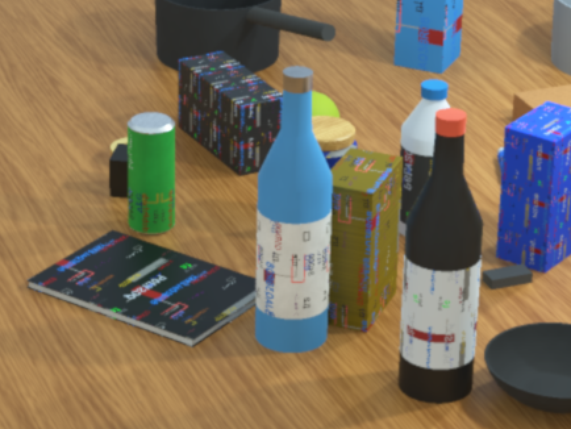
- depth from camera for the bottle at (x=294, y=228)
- About 2.4 m from the camera.
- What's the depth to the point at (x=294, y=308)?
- 2.44 m from the camera.
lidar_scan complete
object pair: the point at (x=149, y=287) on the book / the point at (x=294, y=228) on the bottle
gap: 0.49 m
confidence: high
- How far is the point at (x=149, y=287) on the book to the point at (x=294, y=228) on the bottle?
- No need to estimate: it's 0.49 m.
